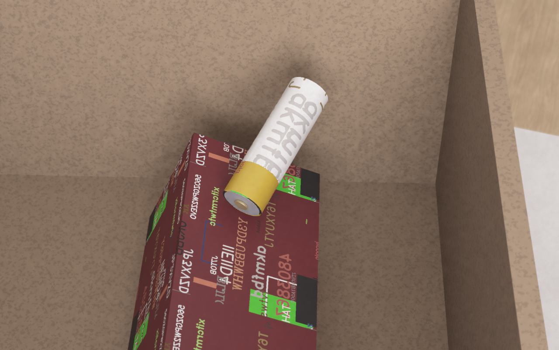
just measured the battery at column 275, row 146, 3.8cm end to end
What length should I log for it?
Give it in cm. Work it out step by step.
True size = 3.8 cm (from the question)
There's nothing to calculate: the length is 3.8 cm.
